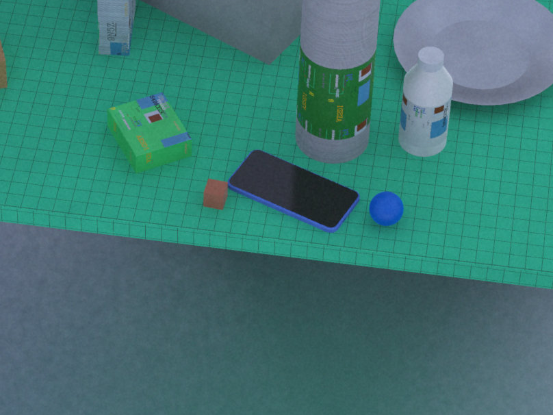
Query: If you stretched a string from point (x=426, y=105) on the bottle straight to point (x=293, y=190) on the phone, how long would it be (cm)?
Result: 18cm.
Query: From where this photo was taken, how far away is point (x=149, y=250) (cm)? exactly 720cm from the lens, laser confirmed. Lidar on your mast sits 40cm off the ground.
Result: 720cm.
